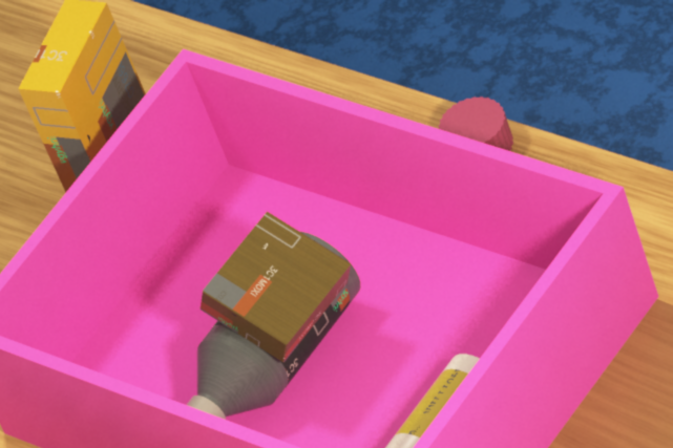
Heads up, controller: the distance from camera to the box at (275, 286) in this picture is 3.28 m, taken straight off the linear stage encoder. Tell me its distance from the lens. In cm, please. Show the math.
Depth = 328.0 cm (given)
So the depth is 328.0 cm.
